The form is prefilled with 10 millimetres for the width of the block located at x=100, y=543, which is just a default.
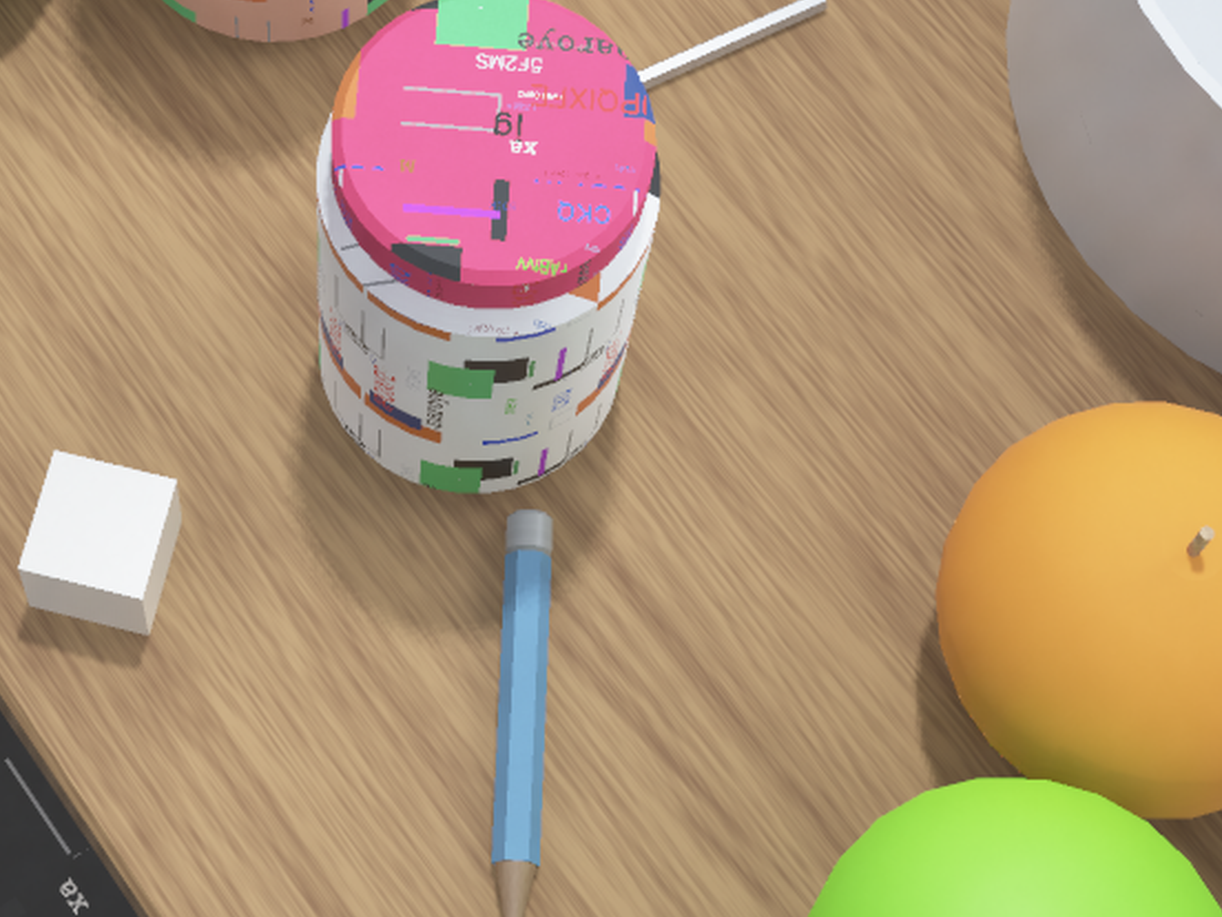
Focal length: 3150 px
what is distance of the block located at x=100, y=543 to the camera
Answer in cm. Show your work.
Physical size ≈ 2.8 cm
Endpoints: (31, 525), (169, 559)
Apparent size = √((169 − 31)² + (559 − 525)²) = 142 px
Distance = focal length × physical size ÷ apparent size = 3150 × 2.8 ÷ 142 = 62.1 cm
